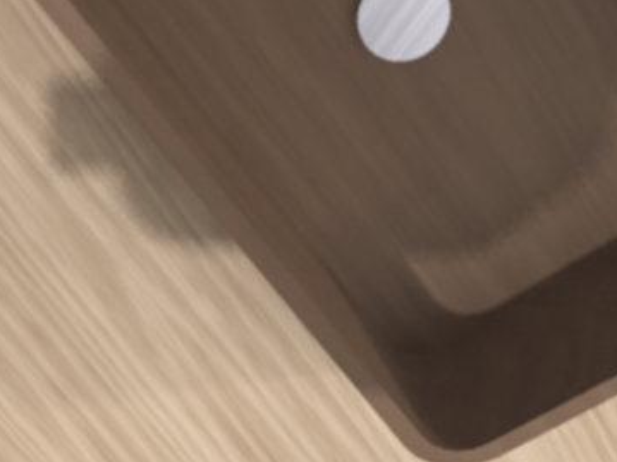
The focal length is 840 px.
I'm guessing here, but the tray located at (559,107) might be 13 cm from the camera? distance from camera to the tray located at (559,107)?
19.5 cm.
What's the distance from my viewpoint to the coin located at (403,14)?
18 cm.
